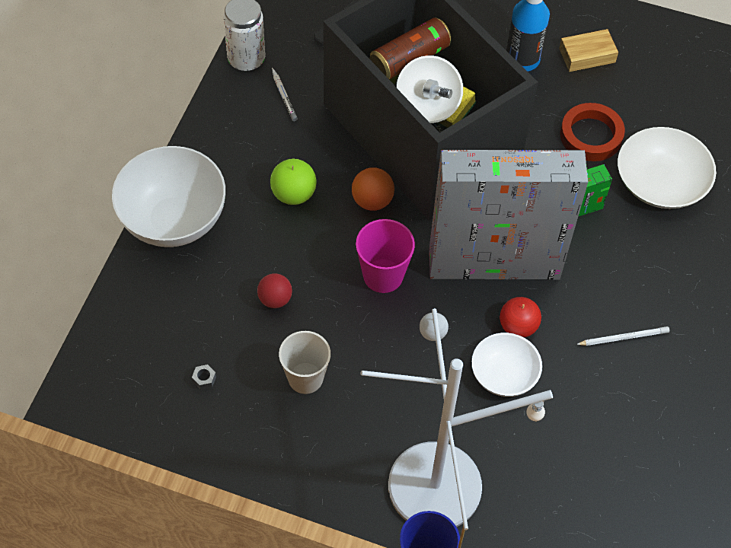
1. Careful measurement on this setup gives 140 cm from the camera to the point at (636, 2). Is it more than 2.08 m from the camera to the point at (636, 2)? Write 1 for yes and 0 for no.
0
